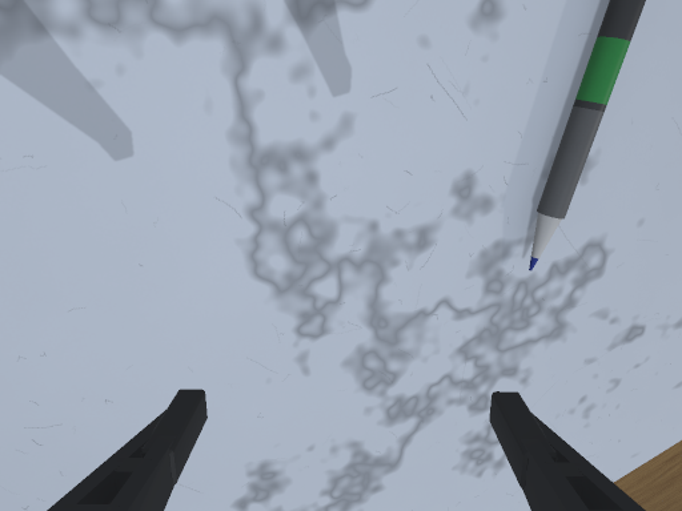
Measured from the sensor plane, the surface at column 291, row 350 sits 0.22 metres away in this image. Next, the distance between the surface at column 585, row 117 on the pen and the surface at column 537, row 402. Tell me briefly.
Straight line: 0.17 metres.

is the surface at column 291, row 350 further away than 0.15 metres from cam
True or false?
True

